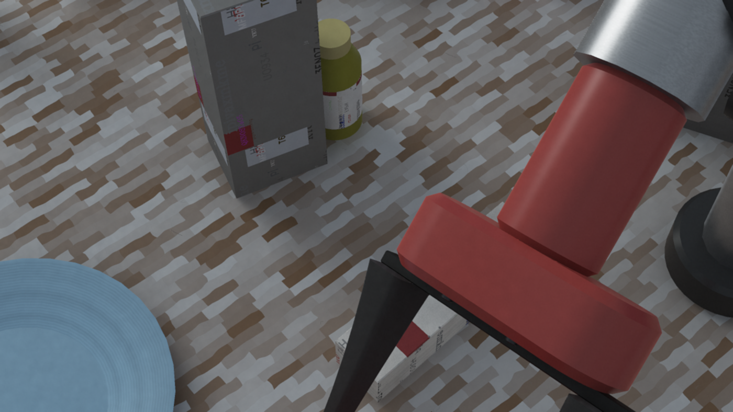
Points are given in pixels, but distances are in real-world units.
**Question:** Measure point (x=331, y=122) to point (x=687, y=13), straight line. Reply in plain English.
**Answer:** roughly 48.4 centimeters

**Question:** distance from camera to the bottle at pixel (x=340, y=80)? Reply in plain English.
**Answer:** 80.5 centimeters or so.

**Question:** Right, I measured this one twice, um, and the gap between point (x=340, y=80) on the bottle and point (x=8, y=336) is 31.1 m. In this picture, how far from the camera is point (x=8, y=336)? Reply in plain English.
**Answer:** Point (x=8, y=336) sits about 76.4 centimeters away.

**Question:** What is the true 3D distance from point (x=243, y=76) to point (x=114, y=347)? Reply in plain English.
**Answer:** Close to 21.6 centimeters.

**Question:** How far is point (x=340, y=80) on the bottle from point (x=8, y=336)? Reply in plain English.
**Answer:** Roughly 31.1 centimeters. The 31.1 m figure must have the wrong number or unit.

